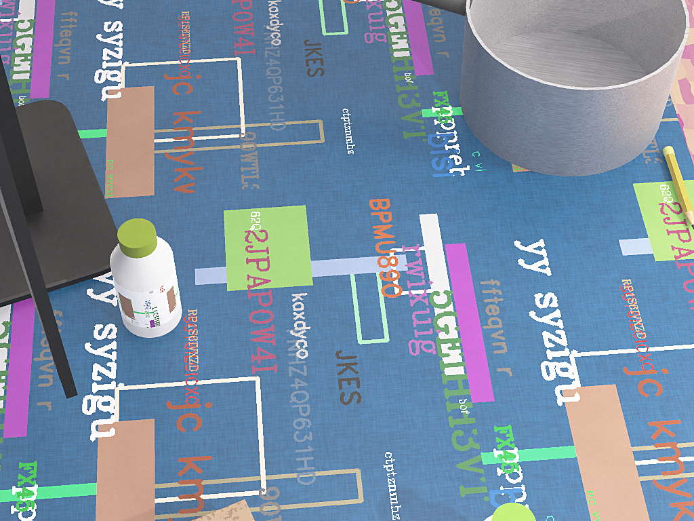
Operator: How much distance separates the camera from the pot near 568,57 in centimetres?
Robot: ~130.1 cm
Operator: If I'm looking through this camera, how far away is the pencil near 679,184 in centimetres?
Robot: ~119.4 cm
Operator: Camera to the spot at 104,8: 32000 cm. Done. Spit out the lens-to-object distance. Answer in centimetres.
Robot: About 134.7 cm, going by the photo. Is 32000 cm a typo?
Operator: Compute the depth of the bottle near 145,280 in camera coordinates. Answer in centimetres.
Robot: ~103.9 cm
